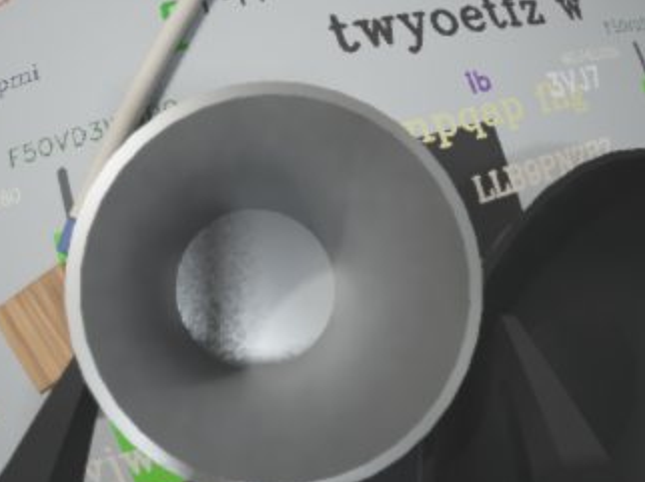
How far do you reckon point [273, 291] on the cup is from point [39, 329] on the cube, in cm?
7.8 cm.
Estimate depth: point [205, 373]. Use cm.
14.6 cm.
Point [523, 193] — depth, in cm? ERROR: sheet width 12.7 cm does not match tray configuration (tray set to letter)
19.9 cm.
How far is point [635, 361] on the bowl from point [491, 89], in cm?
14.2 cm.
